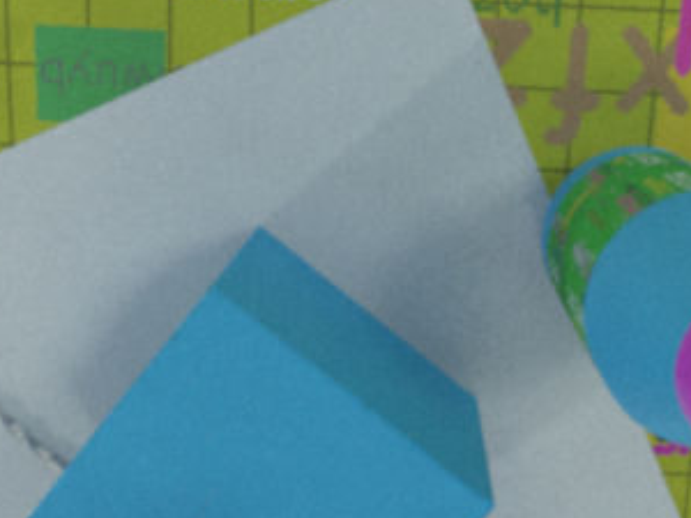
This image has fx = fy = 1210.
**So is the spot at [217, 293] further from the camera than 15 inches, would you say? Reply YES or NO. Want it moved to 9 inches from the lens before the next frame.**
NO.

